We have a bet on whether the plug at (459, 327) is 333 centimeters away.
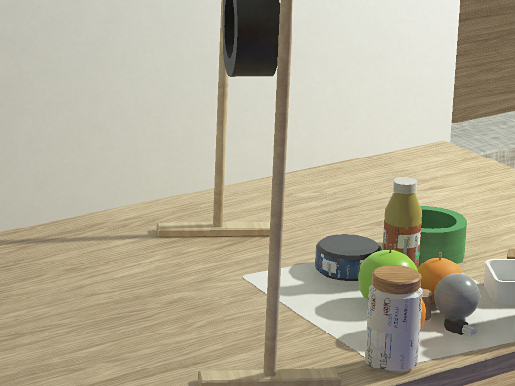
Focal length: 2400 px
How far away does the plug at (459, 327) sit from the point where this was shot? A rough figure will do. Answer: 291 centimeters
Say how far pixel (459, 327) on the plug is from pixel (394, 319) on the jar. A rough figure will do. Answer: 17 centimeters
